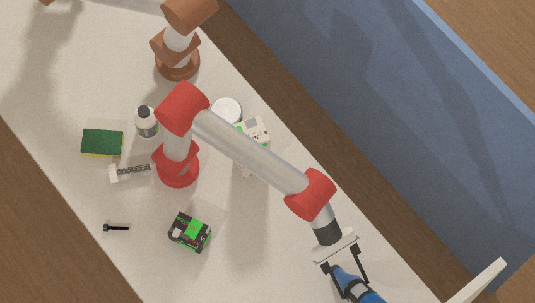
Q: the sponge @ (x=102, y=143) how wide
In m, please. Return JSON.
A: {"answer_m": 0.07}
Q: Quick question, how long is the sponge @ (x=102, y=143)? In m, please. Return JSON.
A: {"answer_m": 0.1}
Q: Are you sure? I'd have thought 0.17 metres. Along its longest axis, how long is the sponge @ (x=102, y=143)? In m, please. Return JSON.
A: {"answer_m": 0.1}
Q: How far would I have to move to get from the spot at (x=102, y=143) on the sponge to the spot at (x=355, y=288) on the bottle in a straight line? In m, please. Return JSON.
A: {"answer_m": 0.74}
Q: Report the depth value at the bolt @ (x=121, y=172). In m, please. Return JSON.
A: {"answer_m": 2.39}
